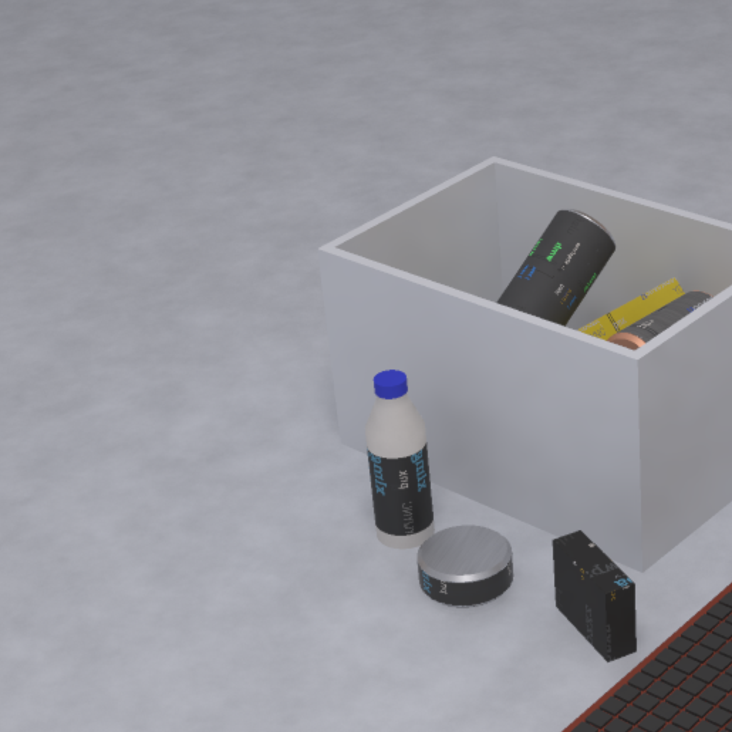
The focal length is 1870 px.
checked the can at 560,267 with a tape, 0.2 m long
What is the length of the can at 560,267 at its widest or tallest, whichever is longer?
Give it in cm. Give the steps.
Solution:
Physical size ≈ 20.0 cm (given)
So the length is 20.0 cm.
